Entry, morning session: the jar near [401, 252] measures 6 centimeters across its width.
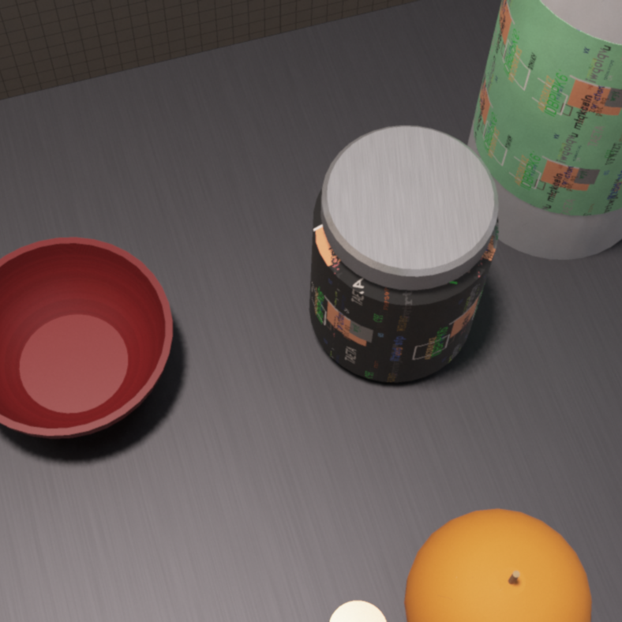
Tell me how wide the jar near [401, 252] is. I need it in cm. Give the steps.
Real size ~ 6.0 cm (as stated)
So the width is 6.0 cm.
